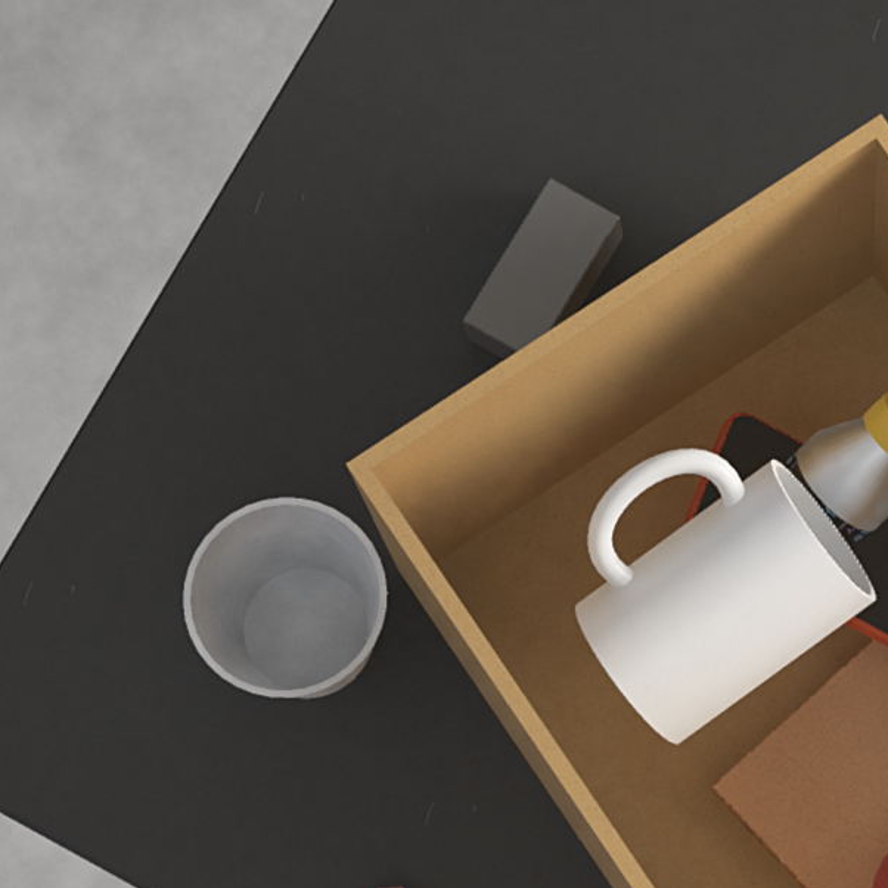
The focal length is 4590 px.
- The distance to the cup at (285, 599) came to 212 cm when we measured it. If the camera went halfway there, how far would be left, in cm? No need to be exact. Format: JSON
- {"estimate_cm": 106}
